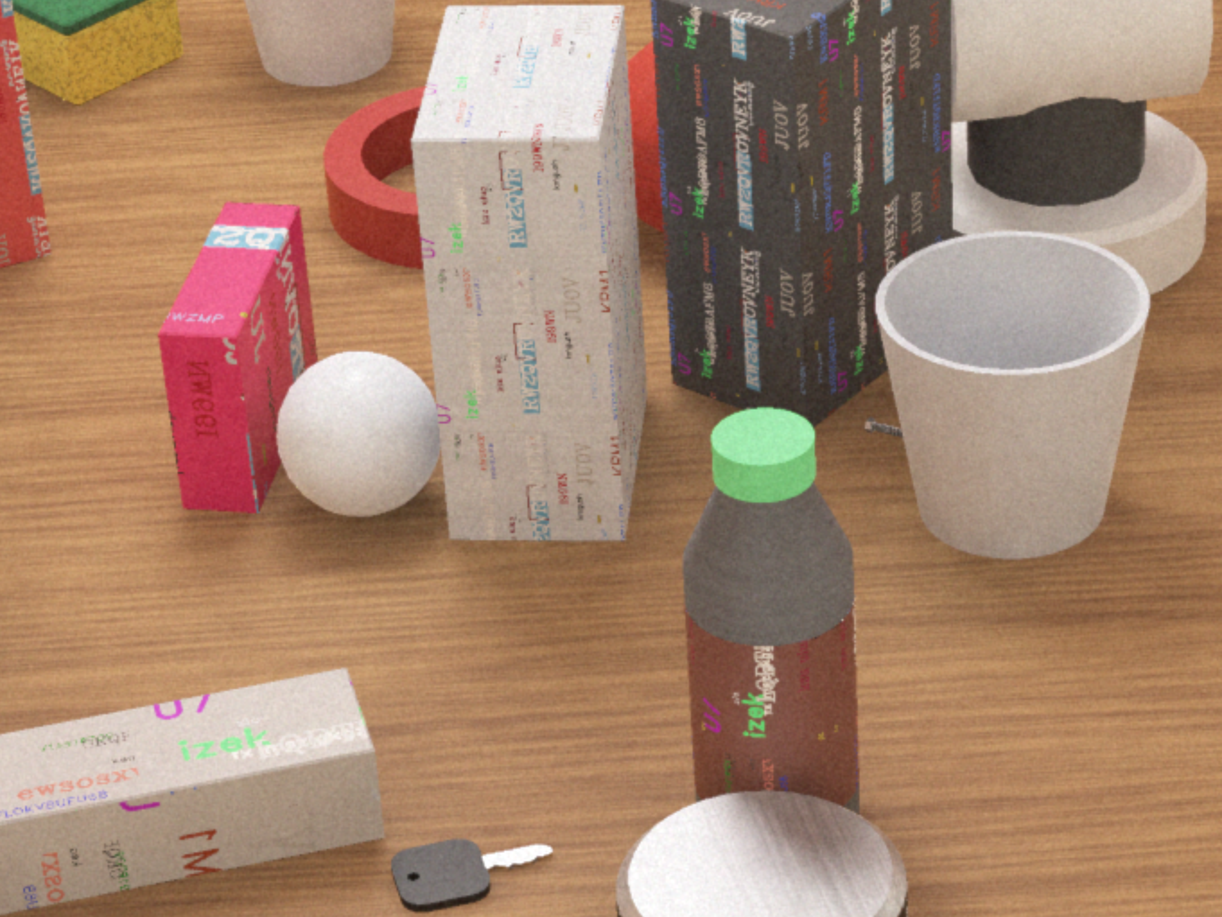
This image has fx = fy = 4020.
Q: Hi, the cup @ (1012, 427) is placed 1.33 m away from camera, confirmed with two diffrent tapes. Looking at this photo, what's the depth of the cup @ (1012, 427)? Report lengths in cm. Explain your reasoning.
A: Distance = 133.0 cm (as stated)
There's nothing to calculate: the depth is 133.0 cm.
